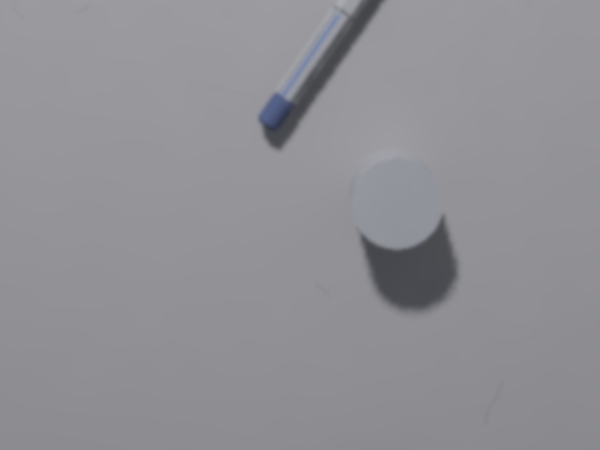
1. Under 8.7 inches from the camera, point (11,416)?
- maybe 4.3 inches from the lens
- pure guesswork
No
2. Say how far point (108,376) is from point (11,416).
Approximately 1.3 inches
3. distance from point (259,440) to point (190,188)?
Approximately 3.1 inches
